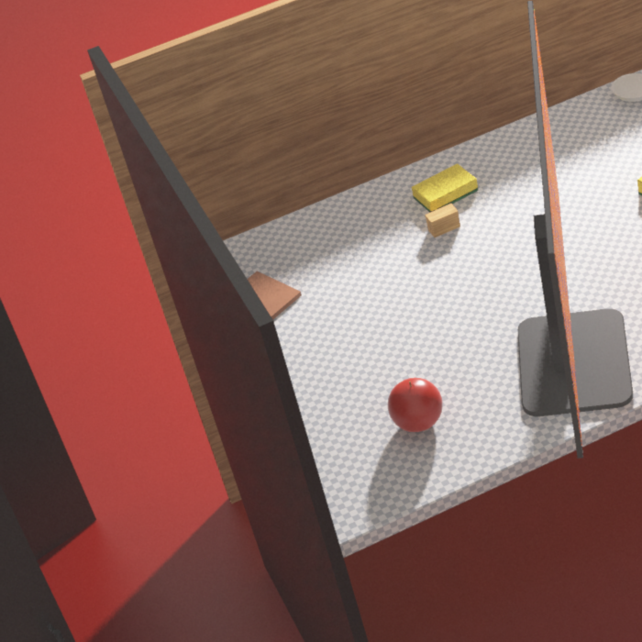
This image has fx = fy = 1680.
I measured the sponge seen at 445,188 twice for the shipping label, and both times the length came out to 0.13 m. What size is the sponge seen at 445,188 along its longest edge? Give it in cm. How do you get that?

Physical span = 13.0 cm (your figure)
There's nothing to calculate: the length is 13.0 cm.
